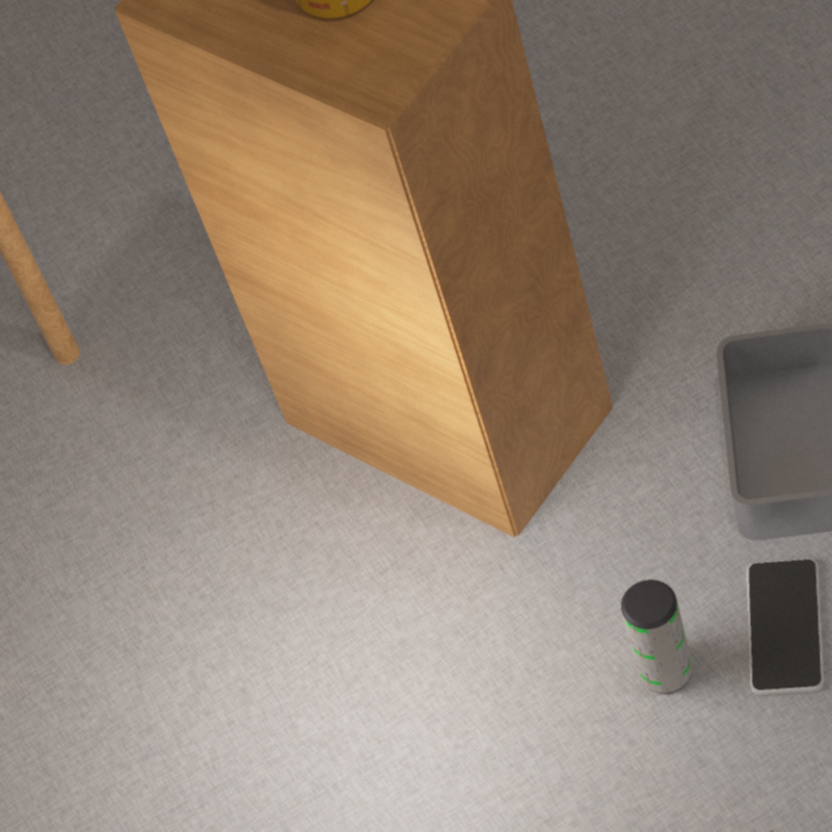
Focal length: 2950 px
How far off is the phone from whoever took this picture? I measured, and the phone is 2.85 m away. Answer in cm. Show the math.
Depth = 285.0 cm (your figure)
No estimate is needed, so the answer is 285.0 cm.
